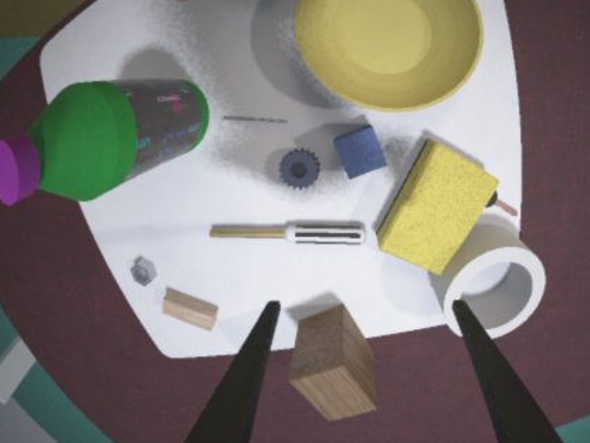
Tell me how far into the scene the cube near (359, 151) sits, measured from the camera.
about 21.4 cm
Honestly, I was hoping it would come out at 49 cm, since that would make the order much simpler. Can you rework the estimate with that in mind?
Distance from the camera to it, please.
about 21.4 cm
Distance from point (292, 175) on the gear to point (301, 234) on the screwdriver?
about 5.1 cm
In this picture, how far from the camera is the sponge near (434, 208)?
about 22.1 cm
